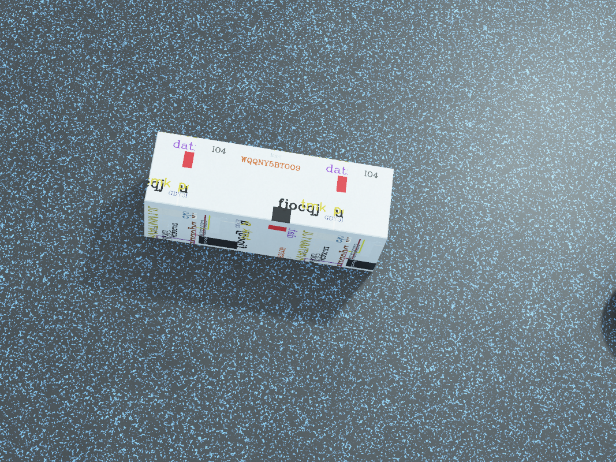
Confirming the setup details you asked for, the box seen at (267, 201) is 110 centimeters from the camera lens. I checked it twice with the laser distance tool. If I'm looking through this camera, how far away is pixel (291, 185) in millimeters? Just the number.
1110
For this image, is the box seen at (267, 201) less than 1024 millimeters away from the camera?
No
